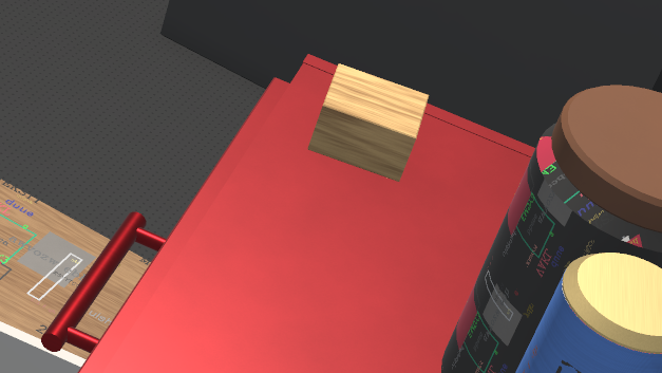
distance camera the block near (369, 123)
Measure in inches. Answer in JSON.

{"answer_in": 36.7}

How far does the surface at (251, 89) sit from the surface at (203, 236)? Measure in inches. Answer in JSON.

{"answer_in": 76.8}

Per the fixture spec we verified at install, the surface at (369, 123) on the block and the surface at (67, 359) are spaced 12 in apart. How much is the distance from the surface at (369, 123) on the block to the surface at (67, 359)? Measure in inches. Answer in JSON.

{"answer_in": 12}

